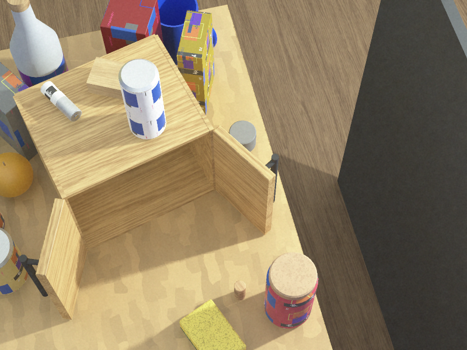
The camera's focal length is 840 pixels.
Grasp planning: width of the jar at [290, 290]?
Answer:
70 millimeters
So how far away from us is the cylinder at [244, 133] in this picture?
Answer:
1404 millimeters
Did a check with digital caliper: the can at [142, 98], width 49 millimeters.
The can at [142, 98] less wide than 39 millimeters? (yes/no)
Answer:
no
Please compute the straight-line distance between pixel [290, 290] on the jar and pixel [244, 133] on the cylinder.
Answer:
320 millimeters
